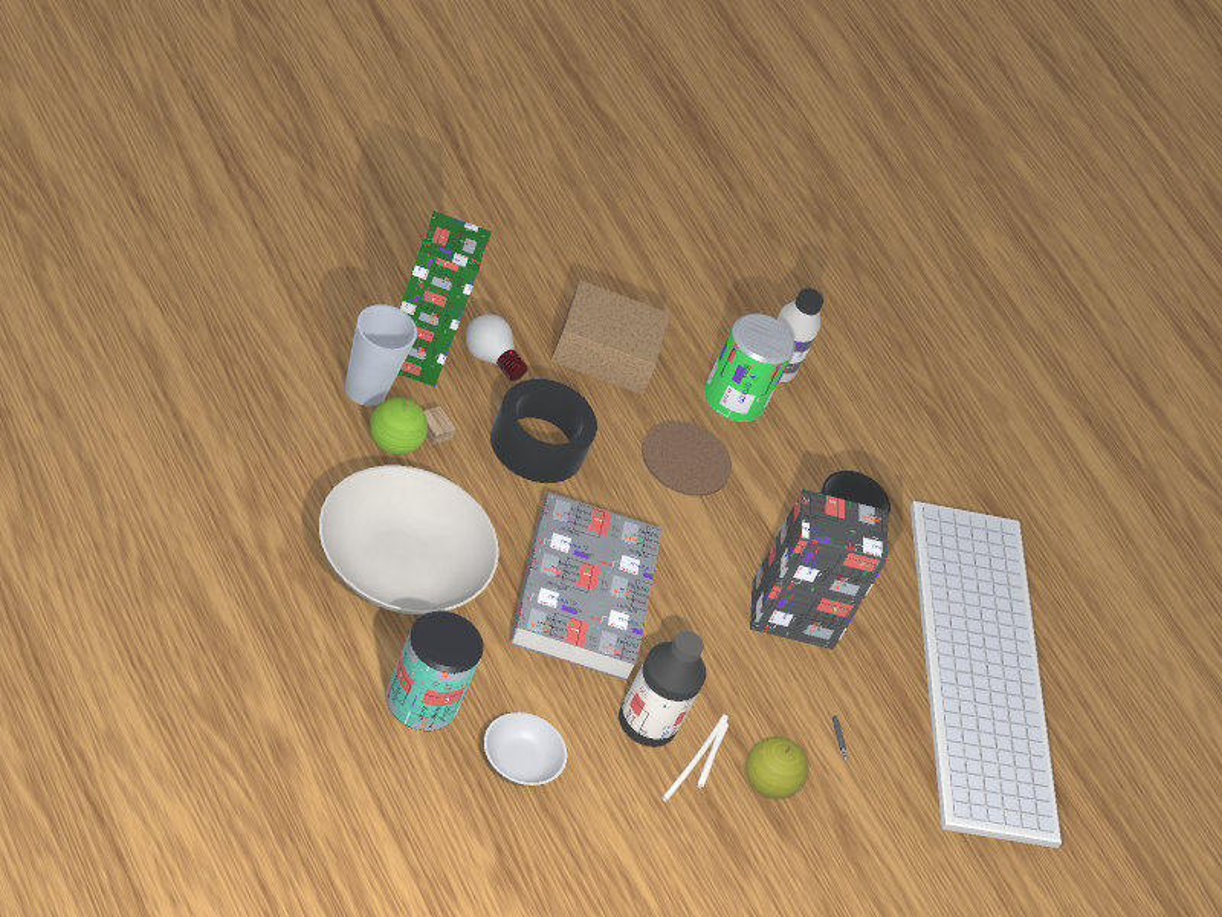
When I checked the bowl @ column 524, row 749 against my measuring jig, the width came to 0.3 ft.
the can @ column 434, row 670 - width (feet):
0.3
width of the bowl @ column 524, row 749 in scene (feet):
0.3
